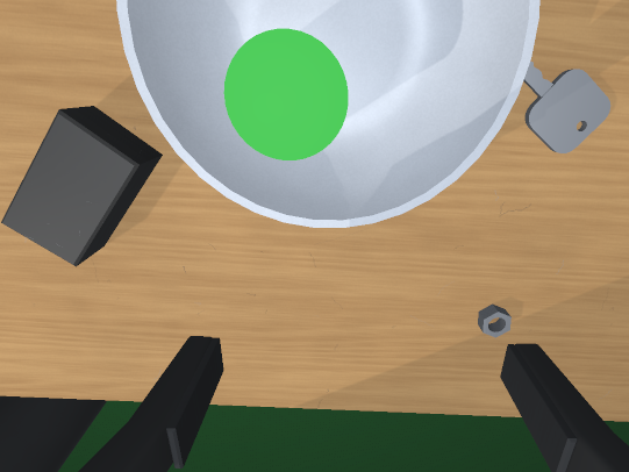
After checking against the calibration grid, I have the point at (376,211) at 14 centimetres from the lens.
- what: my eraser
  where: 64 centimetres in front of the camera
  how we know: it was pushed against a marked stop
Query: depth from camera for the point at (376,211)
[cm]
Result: 14 centimetres
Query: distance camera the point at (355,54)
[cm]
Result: 14 centimetres
